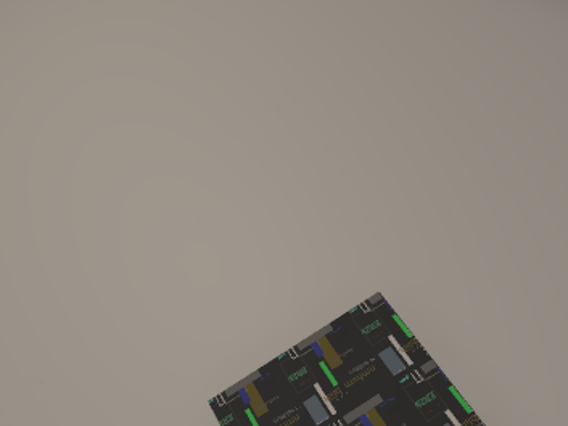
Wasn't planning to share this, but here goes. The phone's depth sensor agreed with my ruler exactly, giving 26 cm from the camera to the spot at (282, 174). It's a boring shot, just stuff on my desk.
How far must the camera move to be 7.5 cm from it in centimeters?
That would be 18.5 cm.
